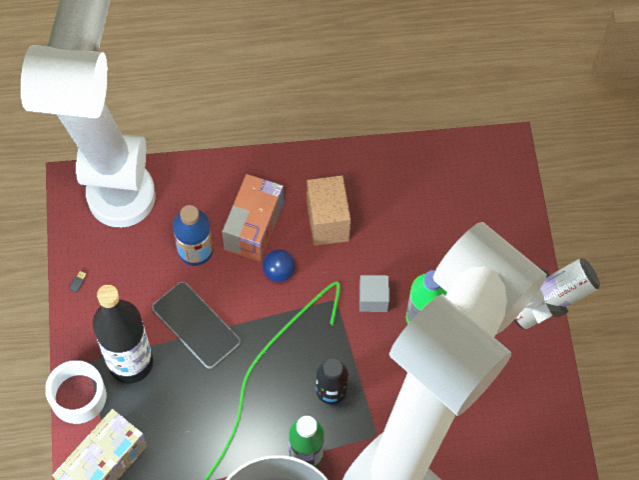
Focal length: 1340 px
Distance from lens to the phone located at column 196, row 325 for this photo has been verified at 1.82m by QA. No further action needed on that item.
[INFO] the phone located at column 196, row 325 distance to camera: 1.82m
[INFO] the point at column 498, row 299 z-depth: 1.35m
